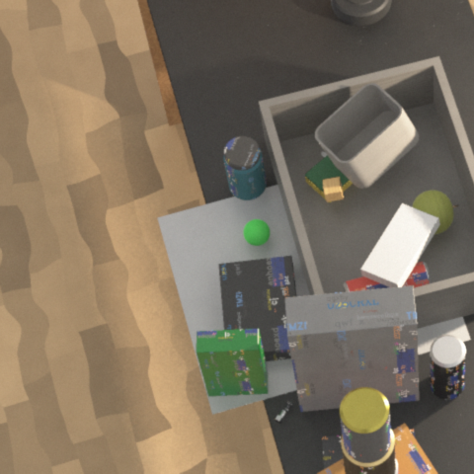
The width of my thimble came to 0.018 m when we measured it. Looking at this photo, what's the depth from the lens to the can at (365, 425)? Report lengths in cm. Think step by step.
True size ≈ 6.3 cm
Edge pixels: (341, 426), (389, 423)
Size in the image = √((389 - 341)² + (426 - 423)²) = 48 px
Focal length ≈ 1890 px
Distance = focal length × true size / size in the image = 1890 × 6.3 / 48 = 248.1 cm
